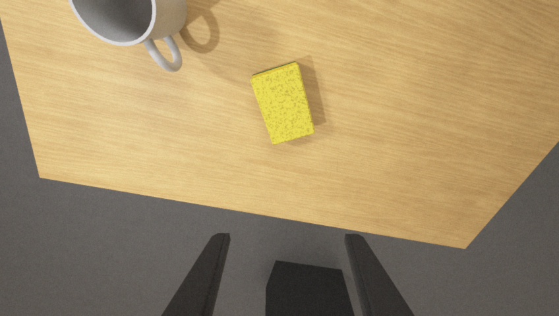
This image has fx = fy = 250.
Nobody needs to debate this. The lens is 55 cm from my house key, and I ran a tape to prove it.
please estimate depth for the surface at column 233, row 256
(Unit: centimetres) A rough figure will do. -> 184 cm
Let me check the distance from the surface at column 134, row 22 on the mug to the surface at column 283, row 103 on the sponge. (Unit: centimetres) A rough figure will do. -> 20 cm
